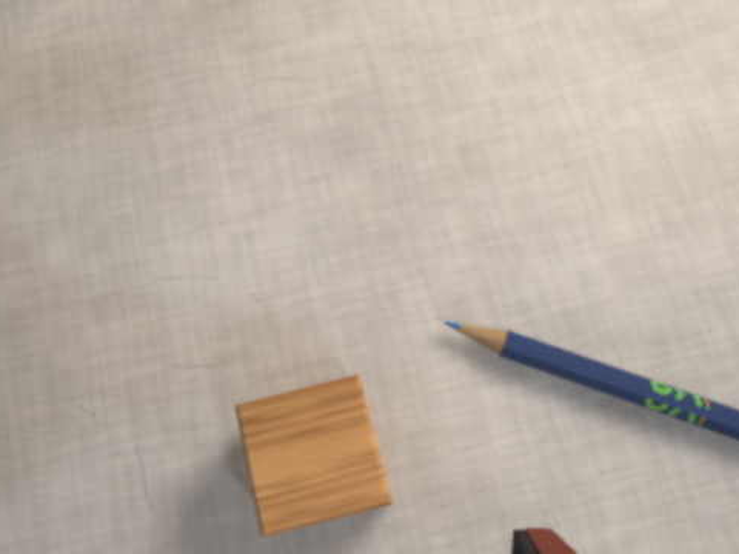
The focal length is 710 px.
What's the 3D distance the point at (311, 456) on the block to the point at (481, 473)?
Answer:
59 mm.
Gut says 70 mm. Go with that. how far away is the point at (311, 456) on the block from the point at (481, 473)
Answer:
59 mm.
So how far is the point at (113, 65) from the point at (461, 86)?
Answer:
129 mm.
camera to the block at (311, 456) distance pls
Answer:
185 mm.
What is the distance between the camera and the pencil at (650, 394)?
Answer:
213 mm.
